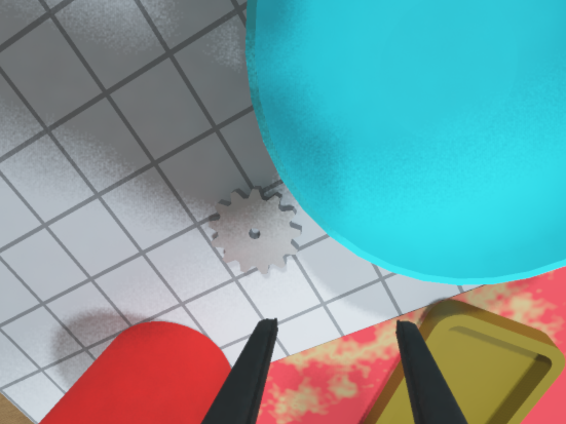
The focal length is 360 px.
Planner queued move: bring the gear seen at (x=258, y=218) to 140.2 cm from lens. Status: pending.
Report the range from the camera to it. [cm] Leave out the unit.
19.8
